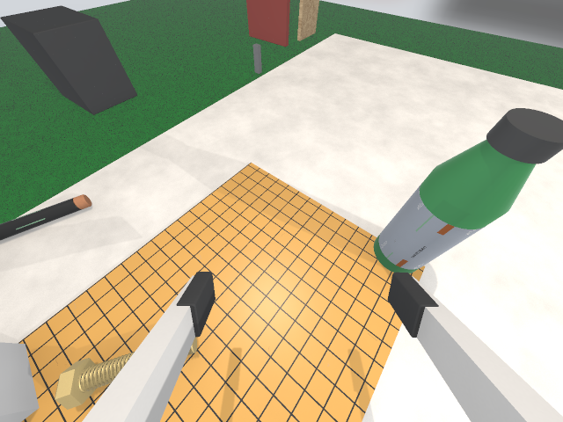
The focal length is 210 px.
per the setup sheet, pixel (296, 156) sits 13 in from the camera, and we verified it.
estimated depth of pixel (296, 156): 13 in
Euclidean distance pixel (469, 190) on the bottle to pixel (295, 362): 7 in
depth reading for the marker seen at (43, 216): 10 in
